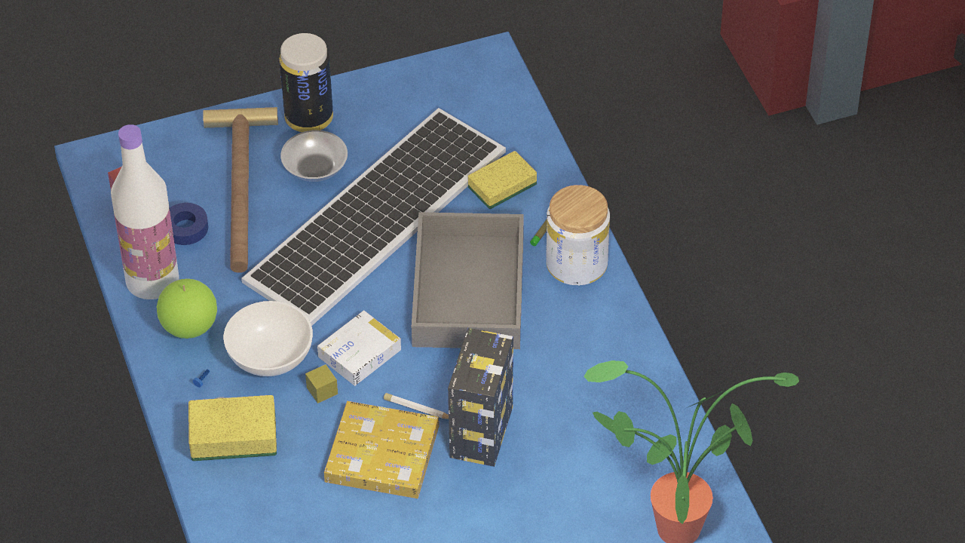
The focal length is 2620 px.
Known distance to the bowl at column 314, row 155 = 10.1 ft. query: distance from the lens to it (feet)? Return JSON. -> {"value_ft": 10.1}
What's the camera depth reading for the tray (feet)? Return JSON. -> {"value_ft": 9.7}
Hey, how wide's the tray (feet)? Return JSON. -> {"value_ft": 0.4}
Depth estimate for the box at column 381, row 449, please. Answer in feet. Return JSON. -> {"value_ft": 9.1}
